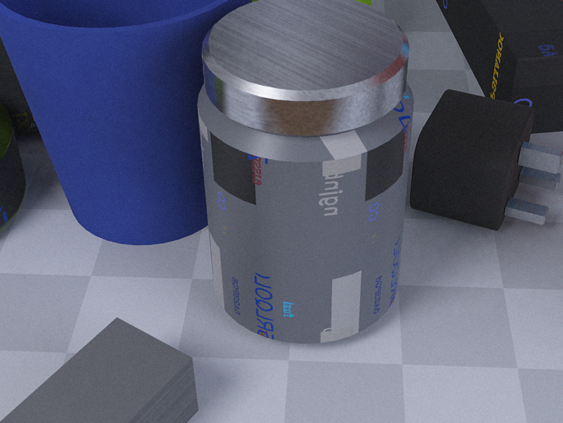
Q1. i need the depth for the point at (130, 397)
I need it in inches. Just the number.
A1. 10.3

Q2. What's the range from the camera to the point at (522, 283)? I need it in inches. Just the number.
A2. 12.9

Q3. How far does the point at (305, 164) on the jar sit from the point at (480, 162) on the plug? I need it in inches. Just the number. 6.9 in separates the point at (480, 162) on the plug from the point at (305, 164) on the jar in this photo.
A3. 6.9

